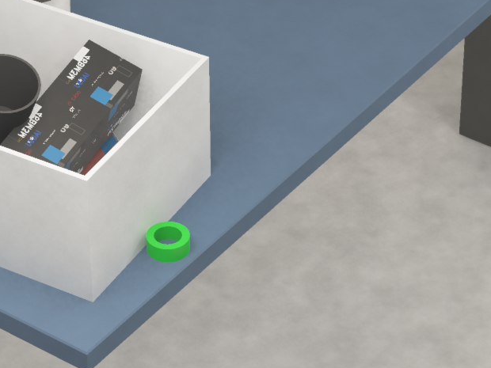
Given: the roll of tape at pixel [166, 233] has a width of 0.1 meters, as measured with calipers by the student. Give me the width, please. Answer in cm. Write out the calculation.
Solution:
Physical size = 10.0 cm (as stated)
There's nothing to calculate: the width is 10.0 cm.
